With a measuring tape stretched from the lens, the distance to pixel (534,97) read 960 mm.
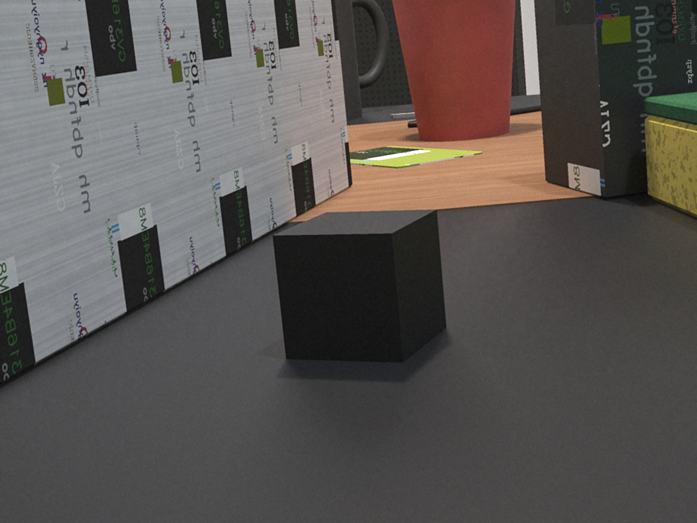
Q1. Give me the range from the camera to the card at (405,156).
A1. Depth: 637 mm.

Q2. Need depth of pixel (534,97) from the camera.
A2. The depth is 960 mm.

